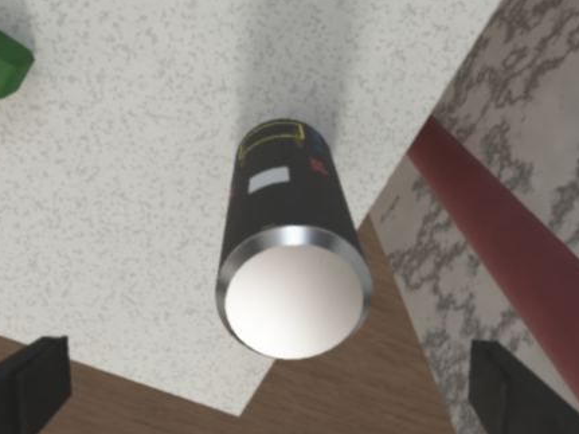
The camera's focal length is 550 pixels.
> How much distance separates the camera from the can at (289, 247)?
Roughly 172 millimetres from the viewpoint.
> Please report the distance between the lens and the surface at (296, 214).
Roughly 182 millimetres.
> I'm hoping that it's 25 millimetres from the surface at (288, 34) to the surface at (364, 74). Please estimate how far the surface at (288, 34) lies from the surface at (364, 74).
approx 44 millimetres
